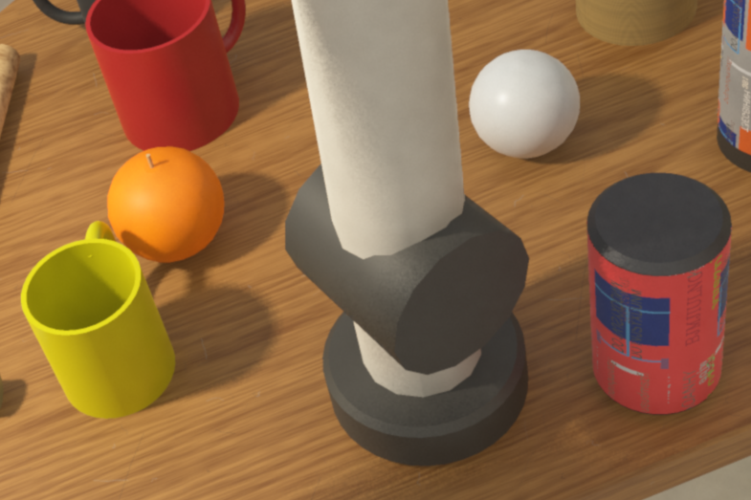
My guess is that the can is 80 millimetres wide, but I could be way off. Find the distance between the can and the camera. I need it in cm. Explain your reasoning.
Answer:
Physical size ≈ 6.3 cm
Endpoints: (589, 293), (726, 293)
Size in pixels = 726 − 589 = 137 px
Focal length ≈ 1380 px
Depth = focal length × physical size ÷ size in pixels = 1380 × 6.3 ÷ 137 = 63.5 cm
